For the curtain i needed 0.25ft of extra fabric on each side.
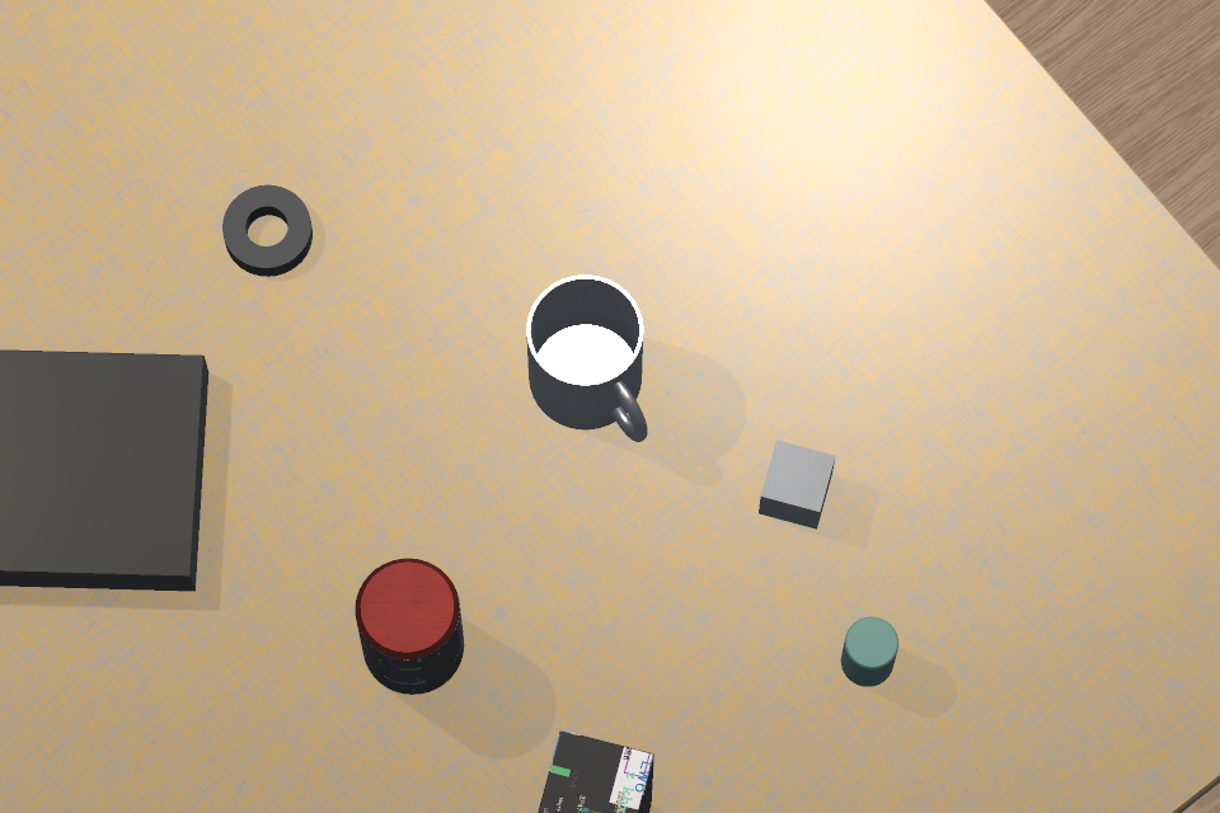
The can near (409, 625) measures 0.2ft across.
